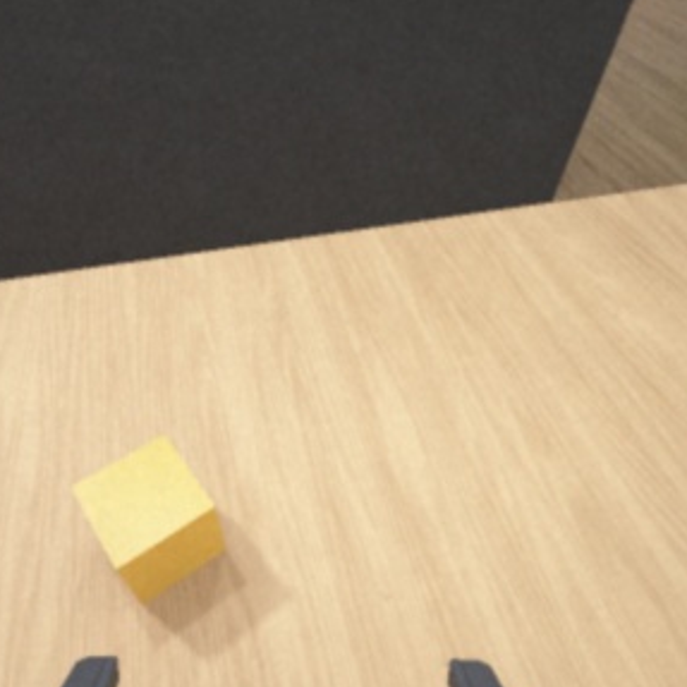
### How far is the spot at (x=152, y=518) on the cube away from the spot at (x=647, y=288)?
26.7 cm

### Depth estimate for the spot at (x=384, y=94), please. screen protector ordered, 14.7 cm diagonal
63.8 cm

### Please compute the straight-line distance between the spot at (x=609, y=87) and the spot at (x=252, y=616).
278.2 cm

